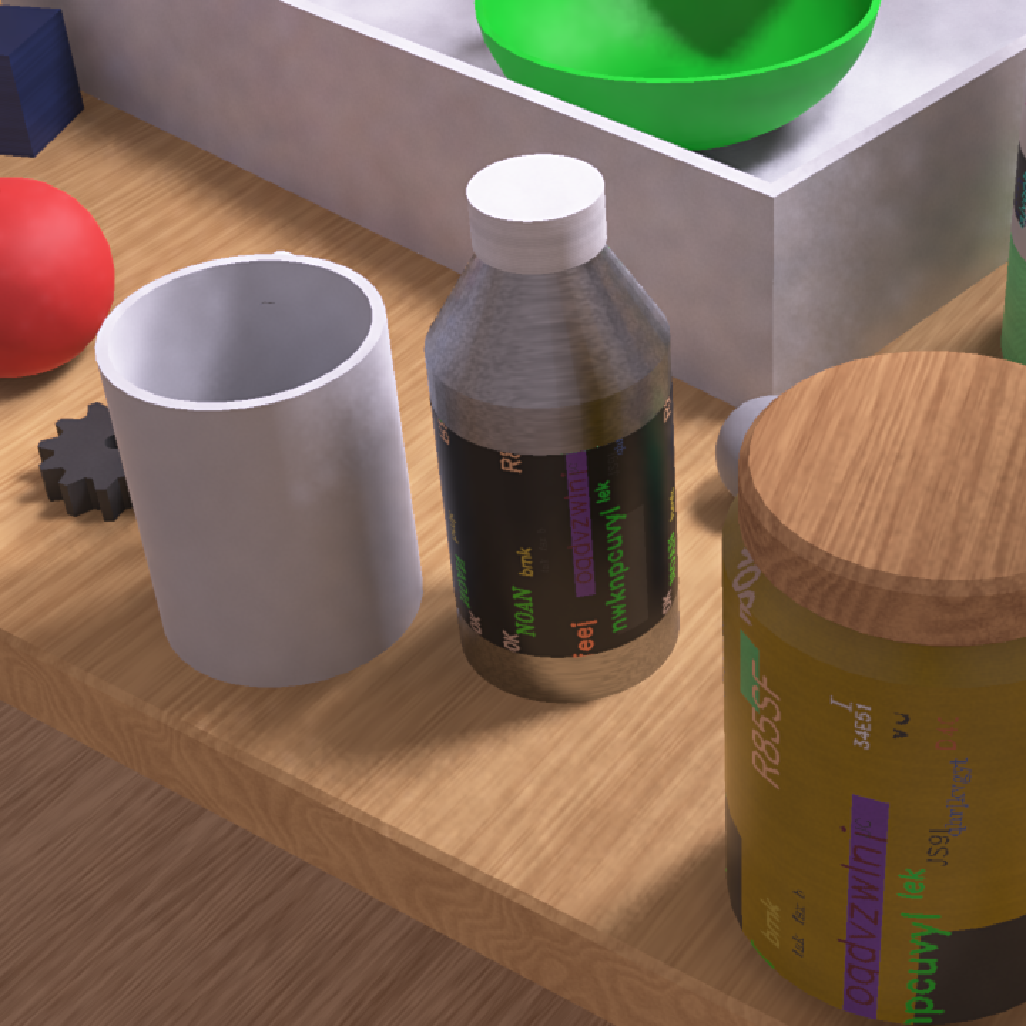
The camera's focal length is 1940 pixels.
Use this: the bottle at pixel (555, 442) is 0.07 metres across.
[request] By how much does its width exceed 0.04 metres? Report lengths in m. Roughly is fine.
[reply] 0.03
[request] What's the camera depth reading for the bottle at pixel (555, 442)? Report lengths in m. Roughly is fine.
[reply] 0.55
